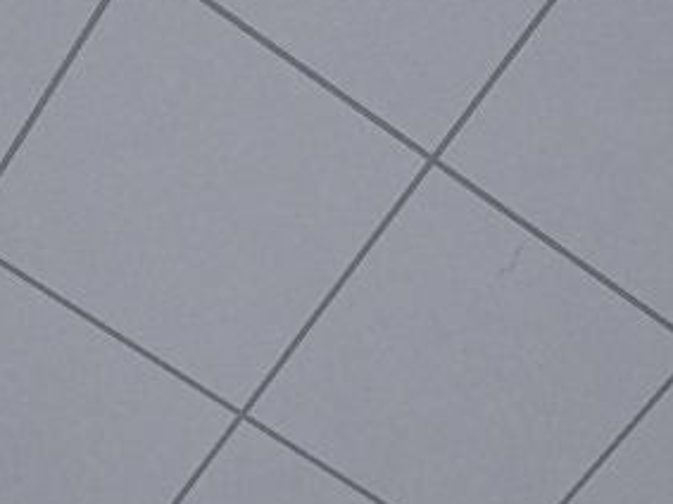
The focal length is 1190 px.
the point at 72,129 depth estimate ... 10.5 cm
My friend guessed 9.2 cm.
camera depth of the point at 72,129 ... 10.5 cm
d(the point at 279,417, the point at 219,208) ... 2.1 cm
